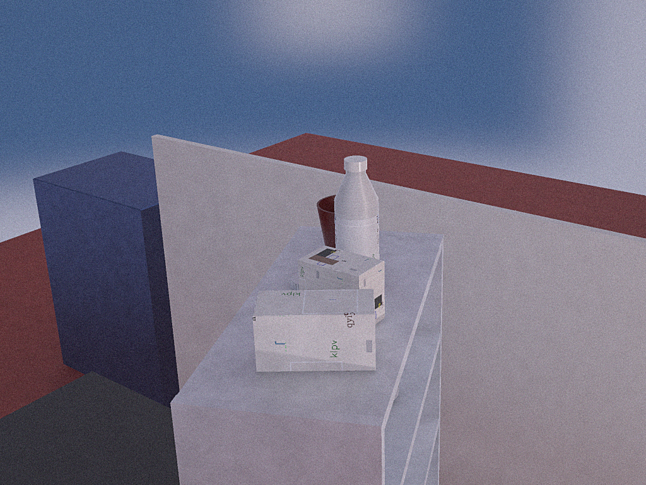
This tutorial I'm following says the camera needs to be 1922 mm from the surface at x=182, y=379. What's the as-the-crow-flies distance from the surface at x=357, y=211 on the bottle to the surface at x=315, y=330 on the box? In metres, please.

The surface at x=357, y=211 on the bottle and the surface at x=315, y=330 on the box are 0.213 m apart.

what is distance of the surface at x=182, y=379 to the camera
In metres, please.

The depth of the surface at x=182, y=379 is 2.627 m.

